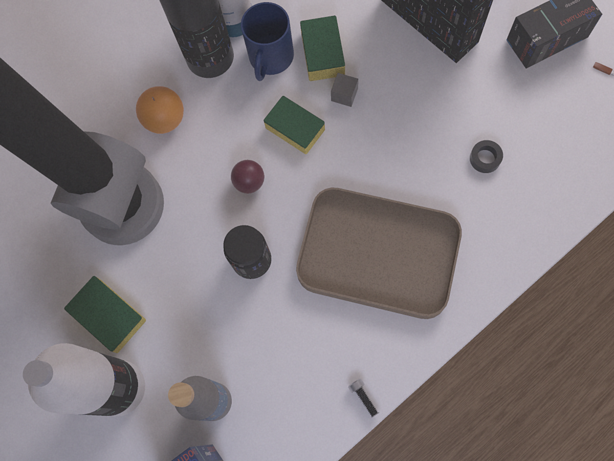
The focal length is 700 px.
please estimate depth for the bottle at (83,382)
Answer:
87.6 centimeters
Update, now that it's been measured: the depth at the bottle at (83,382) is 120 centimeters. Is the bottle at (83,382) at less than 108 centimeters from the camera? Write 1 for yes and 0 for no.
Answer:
0
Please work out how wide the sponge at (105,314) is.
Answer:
9.9 centimeters
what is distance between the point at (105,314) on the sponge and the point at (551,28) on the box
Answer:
119.9 centimeters
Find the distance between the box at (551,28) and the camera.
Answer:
160.2 centimeters
